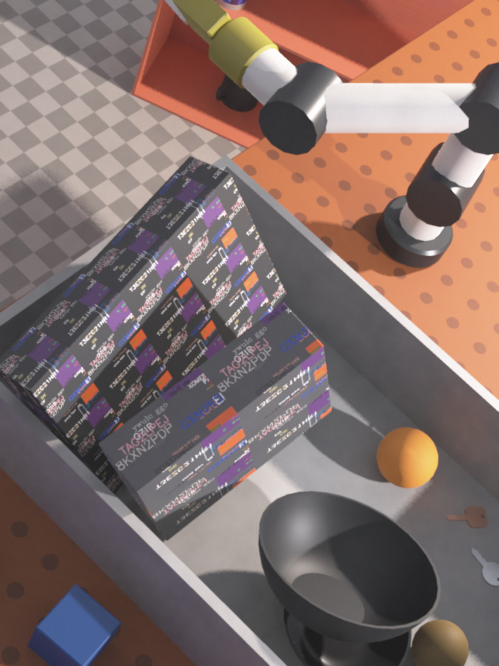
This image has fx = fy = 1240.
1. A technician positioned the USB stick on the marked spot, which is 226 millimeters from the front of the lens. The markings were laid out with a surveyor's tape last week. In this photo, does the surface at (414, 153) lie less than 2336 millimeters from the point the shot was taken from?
Yes.
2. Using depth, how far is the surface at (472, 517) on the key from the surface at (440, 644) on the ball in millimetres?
190 millimeters.
